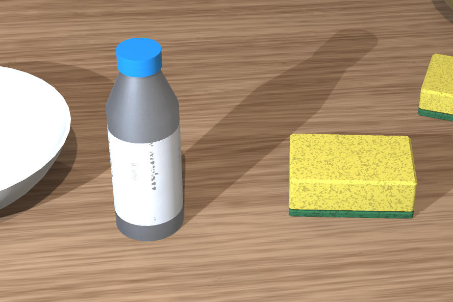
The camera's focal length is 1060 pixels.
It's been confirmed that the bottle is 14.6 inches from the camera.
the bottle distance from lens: 14.6 inches
